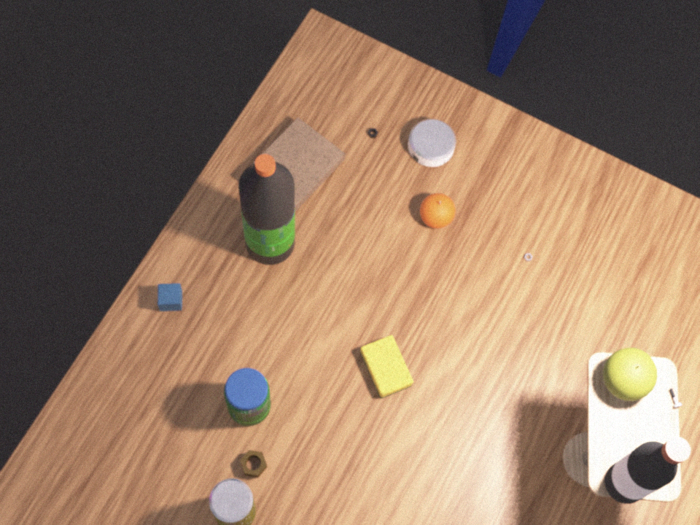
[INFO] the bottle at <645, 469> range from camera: 139cm.
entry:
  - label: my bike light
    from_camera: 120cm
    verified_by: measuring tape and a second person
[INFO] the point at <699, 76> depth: 320cm.
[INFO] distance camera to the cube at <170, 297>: 185cm.
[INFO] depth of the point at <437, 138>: 198cm.
